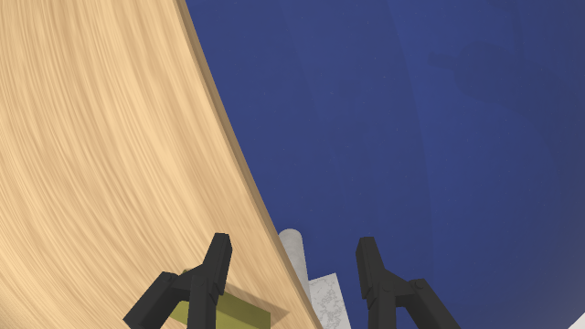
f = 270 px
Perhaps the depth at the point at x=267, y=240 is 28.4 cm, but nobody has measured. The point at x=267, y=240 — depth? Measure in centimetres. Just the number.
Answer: 20.6
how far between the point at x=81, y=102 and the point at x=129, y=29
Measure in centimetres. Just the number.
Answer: 7
